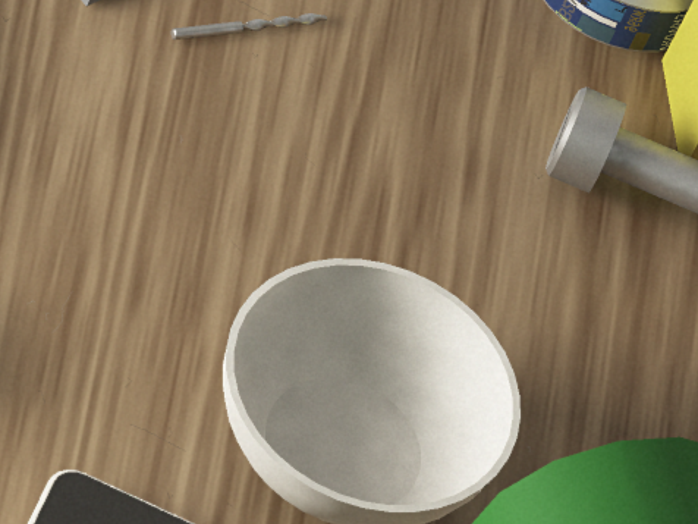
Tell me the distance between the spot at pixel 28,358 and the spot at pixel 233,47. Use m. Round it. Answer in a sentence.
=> The 3D distance between the spot at pixel 28,358 and the spot at pixel 233,47 comes to 0.2 m.
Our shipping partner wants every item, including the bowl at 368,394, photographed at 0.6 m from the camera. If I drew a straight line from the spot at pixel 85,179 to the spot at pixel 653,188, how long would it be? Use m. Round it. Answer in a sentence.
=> The spot at pixel 85,179 and the spot at pixel 653,188 are 0.2 m apart.
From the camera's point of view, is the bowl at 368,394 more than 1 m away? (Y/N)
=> Y.
